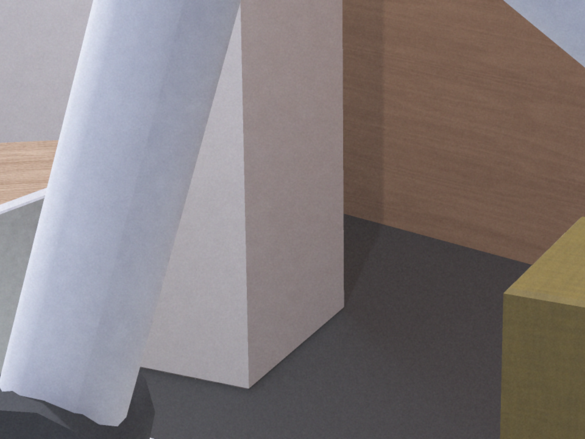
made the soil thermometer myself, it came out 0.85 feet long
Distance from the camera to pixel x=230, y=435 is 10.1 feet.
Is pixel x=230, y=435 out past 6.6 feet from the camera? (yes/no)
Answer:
yes
